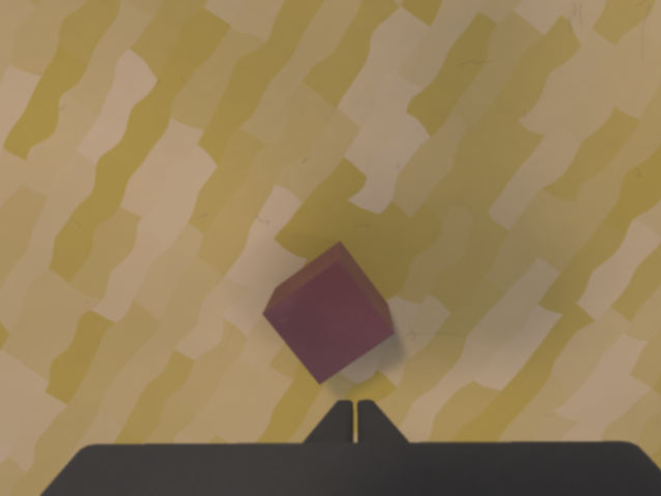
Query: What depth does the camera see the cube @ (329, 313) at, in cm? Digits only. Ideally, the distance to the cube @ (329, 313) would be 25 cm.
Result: 19
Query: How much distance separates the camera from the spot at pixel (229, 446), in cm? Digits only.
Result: 8
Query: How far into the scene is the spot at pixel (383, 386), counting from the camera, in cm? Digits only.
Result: 23
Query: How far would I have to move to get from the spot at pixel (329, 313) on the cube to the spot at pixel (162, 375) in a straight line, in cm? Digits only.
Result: 9
